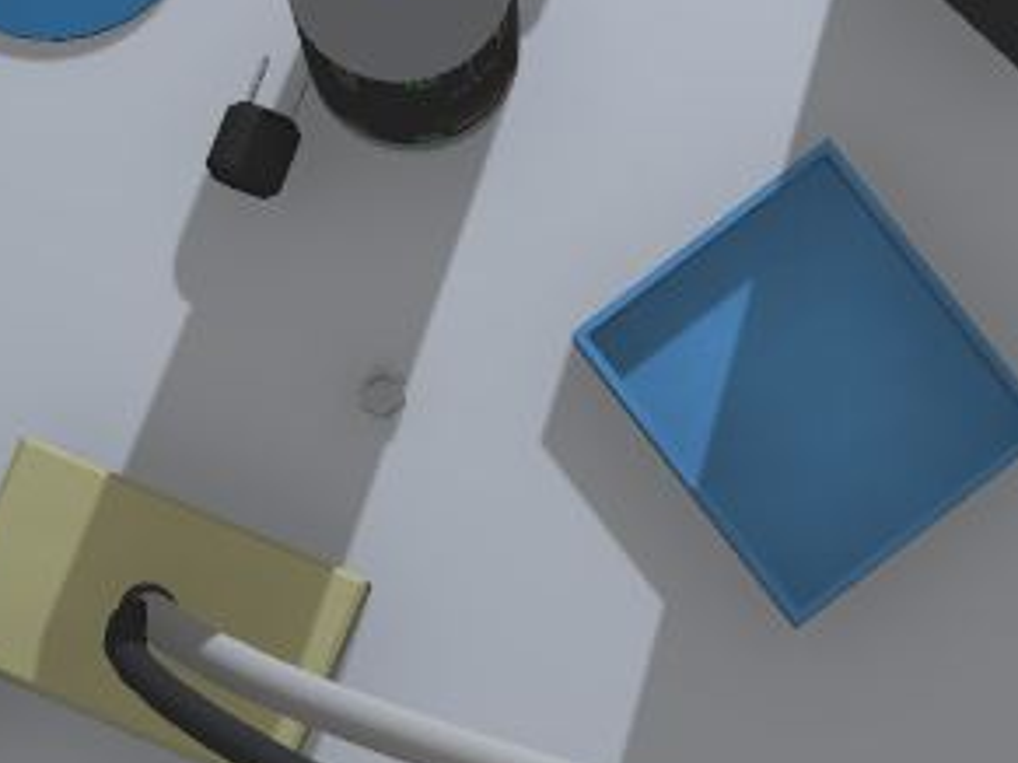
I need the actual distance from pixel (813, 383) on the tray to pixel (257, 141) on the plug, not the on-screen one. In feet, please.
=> 0.6 feet
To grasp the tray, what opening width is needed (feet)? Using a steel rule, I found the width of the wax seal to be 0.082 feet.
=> 0.3 feet
